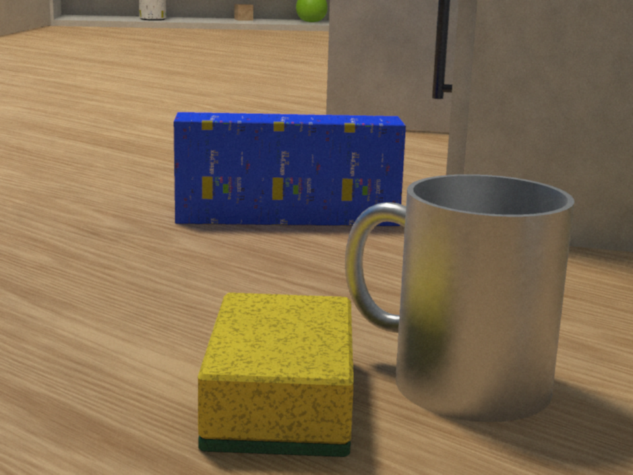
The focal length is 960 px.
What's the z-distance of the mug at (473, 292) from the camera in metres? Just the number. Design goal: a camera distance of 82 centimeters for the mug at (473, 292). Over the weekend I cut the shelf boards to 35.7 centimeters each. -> 0.446
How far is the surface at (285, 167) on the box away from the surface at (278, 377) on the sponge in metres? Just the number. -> 0.358
